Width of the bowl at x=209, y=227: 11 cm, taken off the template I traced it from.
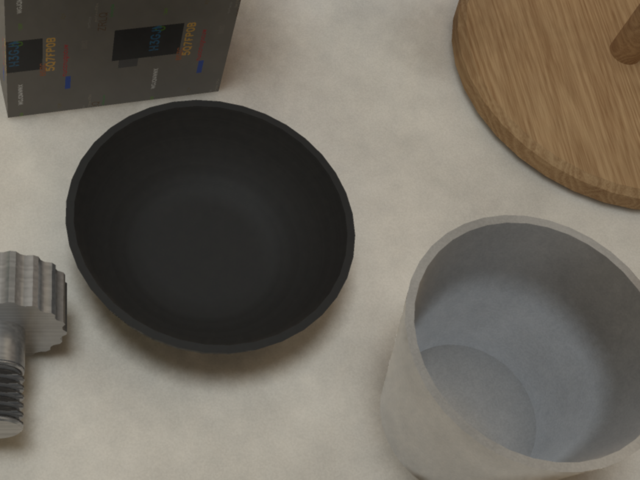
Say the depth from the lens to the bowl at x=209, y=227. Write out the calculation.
True size ≈ 11.0 cm (your figure)
Edge pixels: (79, 162), (339, 292)
Apparent size = √((339 − 79)² + (292 − 162)²) = 291 px
Focal length ≈ 1080 px
Distance = focal length × true size ÷ apparent size = 1080 × 11.0 ÷ 291 = 40.8 cm
